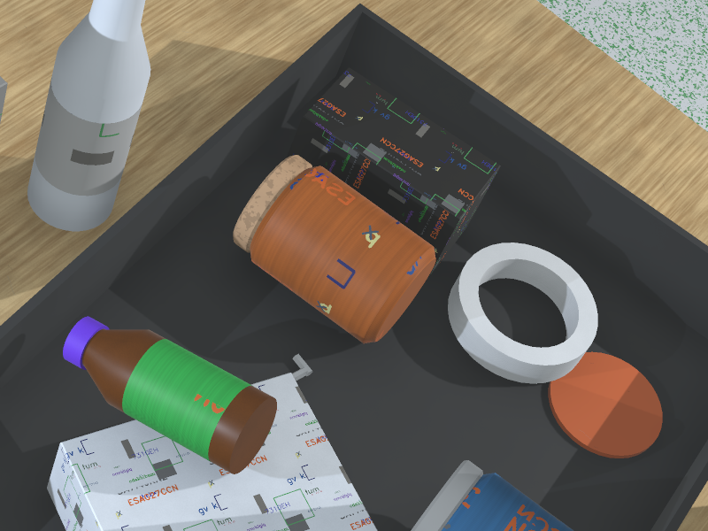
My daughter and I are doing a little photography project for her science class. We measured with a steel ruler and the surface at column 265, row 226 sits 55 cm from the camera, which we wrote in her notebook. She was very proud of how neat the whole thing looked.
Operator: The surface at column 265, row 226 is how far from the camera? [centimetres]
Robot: 55 cm
